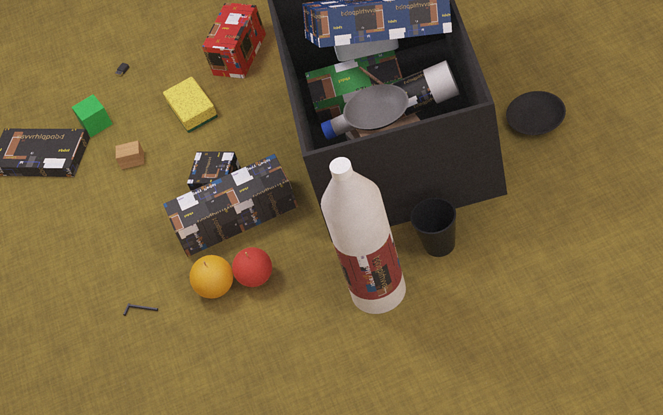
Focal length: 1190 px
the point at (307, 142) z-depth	6.3ft.
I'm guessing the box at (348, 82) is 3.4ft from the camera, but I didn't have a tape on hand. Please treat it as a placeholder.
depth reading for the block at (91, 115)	7.3ft.
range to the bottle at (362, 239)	5.6ft.
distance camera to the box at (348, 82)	6.8ft.
